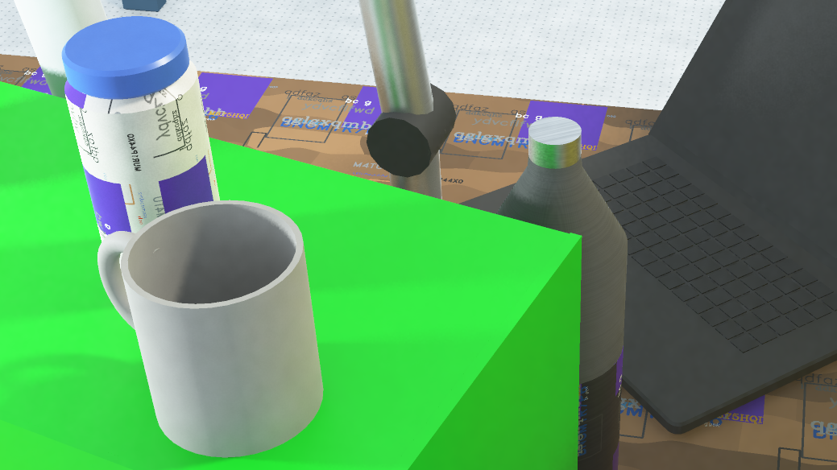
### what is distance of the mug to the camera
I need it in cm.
58cm.

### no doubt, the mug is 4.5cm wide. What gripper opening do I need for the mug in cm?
4.5cm.

